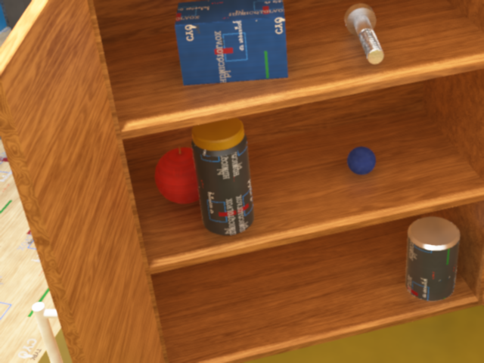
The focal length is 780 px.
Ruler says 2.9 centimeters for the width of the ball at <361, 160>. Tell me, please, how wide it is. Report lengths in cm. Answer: 2.9 cm
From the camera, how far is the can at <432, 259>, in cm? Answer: 84.6 cm
